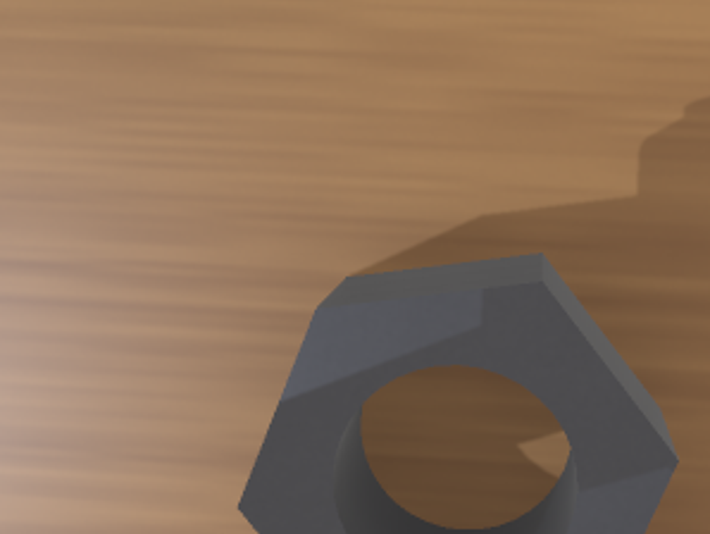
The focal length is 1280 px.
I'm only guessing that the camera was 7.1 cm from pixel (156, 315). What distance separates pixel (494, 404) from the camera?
14.5 cm.
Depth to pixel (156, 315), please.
14.9 cm.
